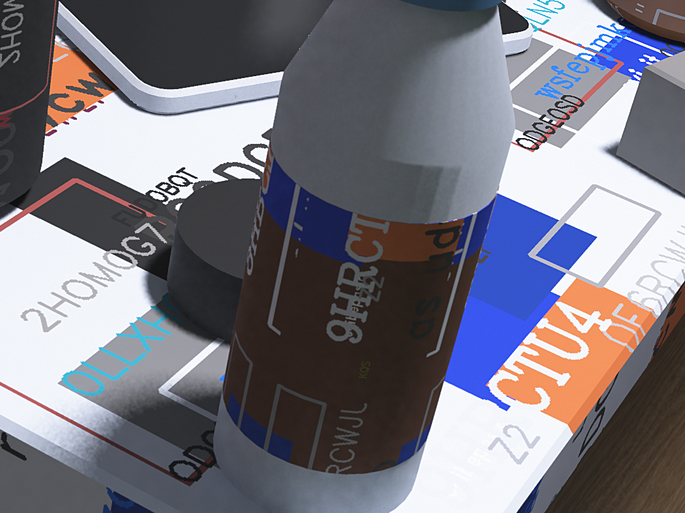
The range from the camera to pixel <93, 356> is 0.394 m.
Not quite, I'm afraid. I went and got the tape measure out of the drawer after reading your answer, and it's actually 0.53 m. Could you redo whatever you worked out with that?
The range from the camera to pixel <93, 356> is 0.53 m.
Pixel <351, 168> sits 0.421 m from the camera.
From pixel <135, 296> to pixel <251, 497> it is 0.1 m.
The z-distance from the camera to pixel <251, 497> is 0.489 m.
